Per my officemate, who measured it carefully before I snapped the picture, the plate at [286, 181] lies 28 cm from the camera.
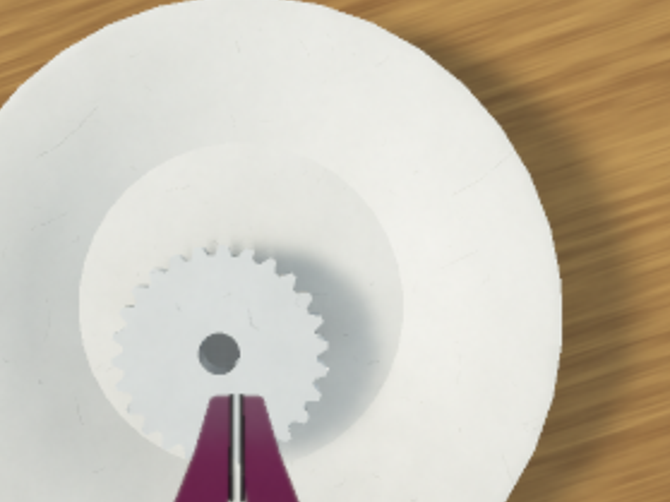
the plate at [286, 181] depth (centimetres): 28
